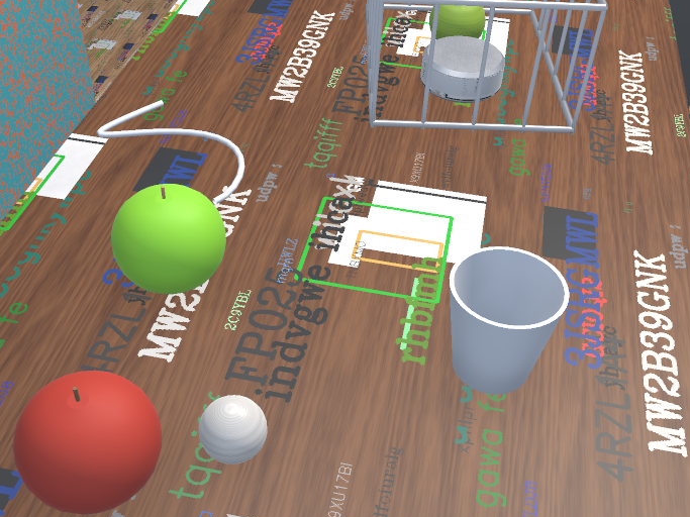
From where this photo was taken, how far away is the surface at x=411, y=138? 32 inches
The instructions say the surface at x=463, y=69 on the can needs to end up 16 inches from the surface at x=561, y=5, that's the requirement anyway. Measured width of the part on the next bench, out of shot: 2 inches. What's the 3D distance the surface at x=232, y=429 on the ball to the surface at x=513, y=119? 19 inches
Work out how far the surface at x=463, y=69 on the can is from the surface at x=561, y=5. 5 inches
